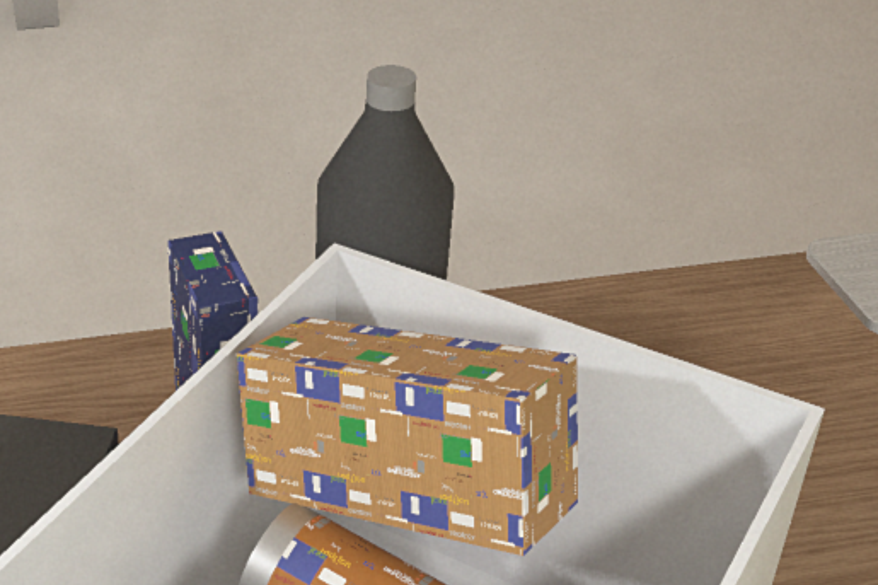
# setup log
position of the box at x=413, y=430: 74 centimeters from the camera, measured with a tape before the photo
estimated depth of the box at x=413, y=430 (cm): 74
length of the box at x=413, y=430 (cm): 18.2
